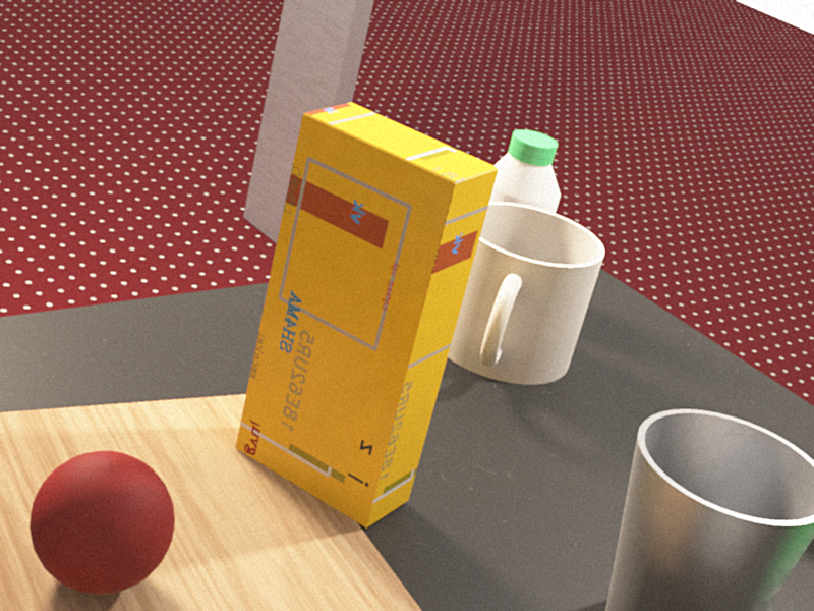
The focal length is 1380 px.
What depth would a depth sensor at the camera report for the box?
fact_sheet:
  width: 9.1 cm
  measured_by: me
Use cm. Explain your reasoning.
Real span ≈ 9.1 cm (your figure)
Opposite edges: (267, 290), (451, 340)
Span in the image = √((451 − 267)² + (340 − 290)²) = 191 px
Distance = focal length × real span / span in the image = 1380 × 9.1 / 191 = 65.7 cm
